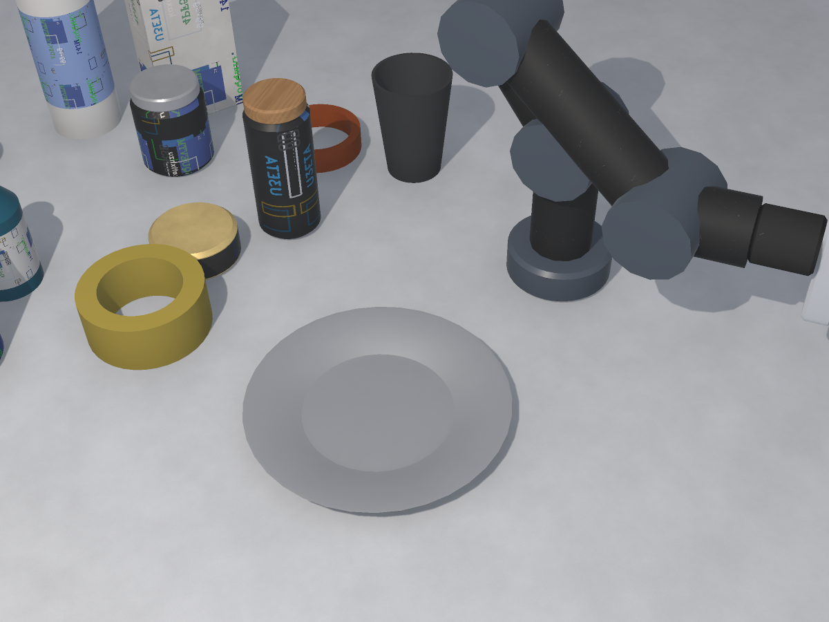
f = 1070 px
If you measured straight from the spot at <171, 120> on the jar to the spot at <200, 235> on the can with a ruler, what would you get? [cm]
I'd say 14.5 centimeters.
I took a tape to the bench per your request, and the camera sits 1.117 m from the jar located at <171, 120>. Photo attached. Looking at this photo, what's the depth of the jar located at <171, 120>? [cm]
That's given as 111.7 centimeters.
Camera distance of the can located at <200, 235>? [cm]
It's 104.7 centimeters away.
